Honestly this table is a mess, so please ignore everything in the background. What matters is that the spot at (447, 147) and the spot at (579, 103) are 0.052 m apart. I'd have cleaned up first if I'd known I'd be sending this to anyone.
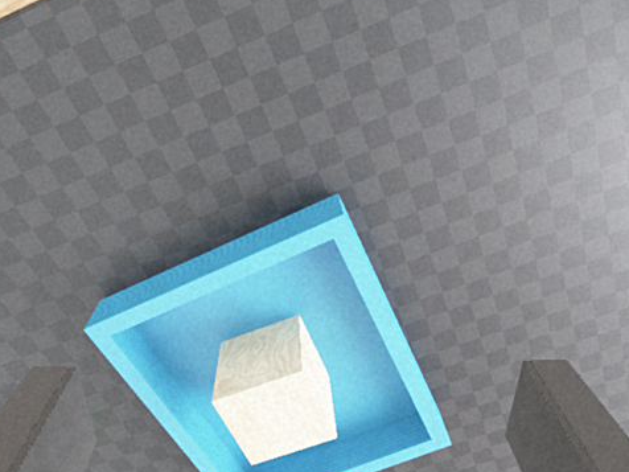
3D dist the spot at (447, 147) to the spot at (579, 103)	0.052 m
